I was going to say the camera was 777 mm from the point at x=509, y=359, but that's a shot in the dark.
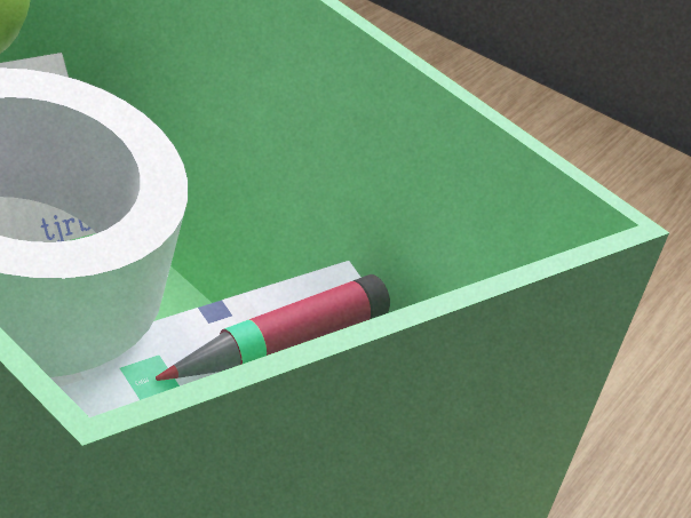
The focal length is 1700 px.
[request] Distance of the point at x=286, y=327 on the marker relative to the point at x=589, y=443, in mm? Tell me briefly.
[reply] Estimated: 219 mm.
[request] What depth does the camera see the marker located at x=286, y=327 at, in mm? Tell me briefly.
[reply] 622 mm or so.
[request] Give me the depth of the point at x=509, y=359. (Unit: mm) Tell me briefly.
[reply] 577 mm, roughly.
